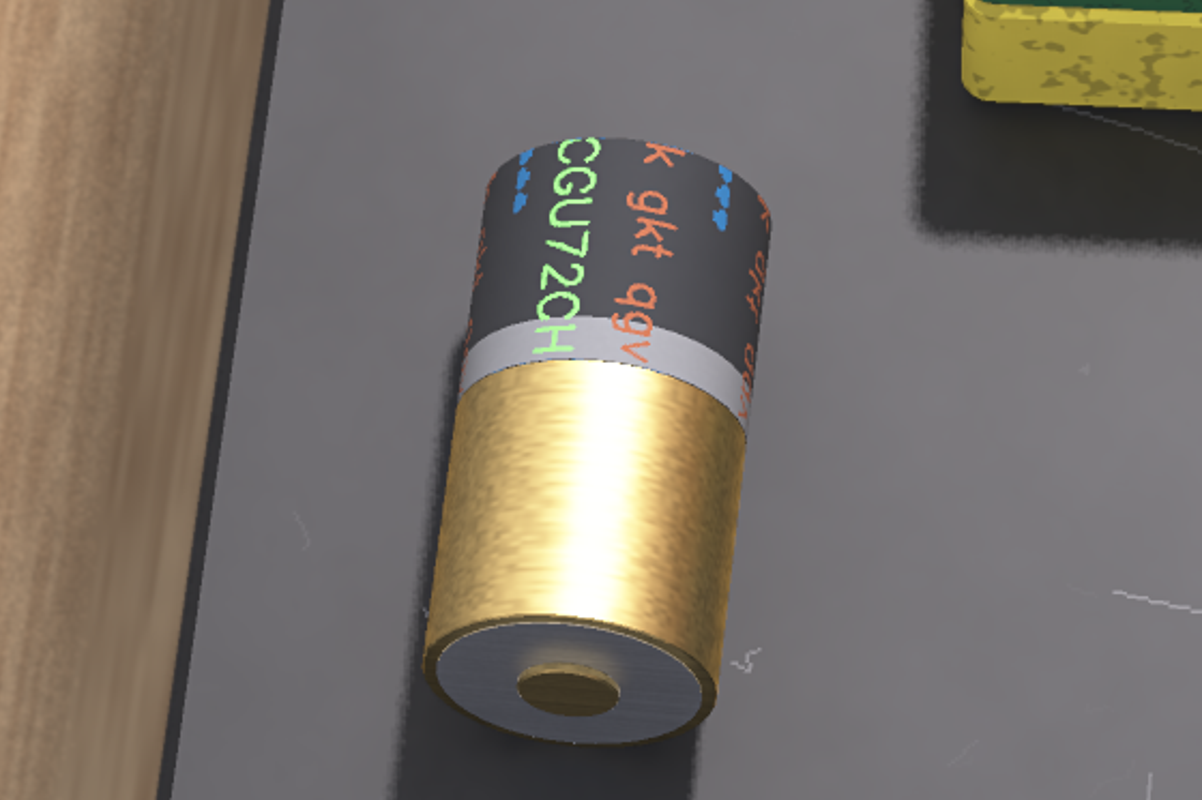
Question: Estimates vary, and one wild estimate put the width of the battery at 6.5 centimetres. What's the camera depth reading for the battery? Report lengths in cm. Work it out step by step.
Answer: Physical size ≈ 3.2 cm
Edges: (456, 423), (743, 461)
Size in the image = √((743 − 456)² + (461 − 423)²) = 290 px
Focal length ≈ 7810 px
Distance from the camera = focal length × physical size / size in the image = 7810 × 3.2 / 290 = 86.2 cm
